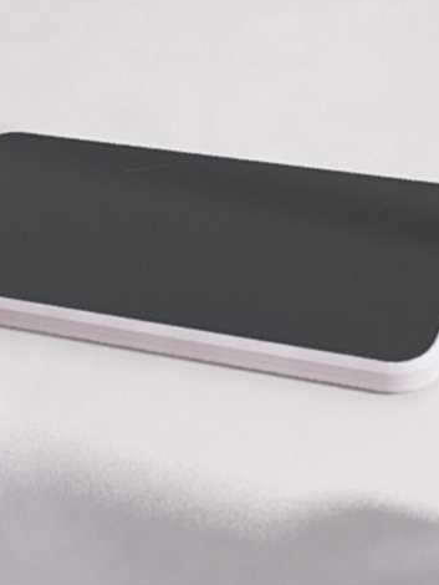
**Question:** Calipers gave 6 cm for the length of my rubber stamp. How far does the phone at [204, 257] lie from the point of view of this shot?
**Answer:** The phone at [204, 257] sits about 42.6 cm away.

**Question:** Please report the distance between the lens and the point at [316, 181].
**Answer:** 44.5 cm from the camera.

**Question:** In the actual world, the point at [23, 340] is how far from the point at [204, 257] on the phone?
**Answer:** 4.7 cm or so.

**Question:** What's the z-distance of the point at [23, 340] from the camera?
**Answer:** Maybe 42.3 cm.

